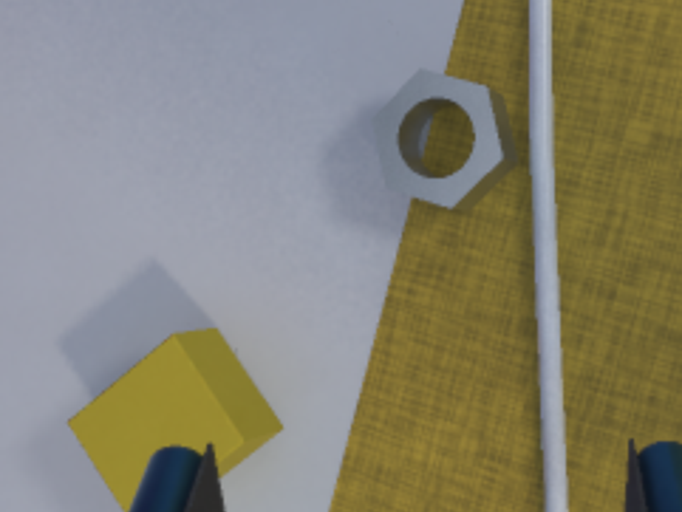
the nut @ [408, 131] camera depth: 28.5 centimetres
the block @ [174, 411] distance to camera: 29.6 centimetres
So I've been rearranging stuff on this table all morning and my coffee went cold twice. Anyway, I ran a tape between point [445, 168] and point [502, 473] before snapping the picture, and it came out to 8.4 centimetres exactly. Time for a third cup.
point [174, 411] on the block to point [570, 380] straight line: 10.6 centimetres
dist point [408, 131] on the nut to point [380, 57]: 2.7 centimetres
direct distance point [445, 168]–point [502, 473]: 8.4 centimetres
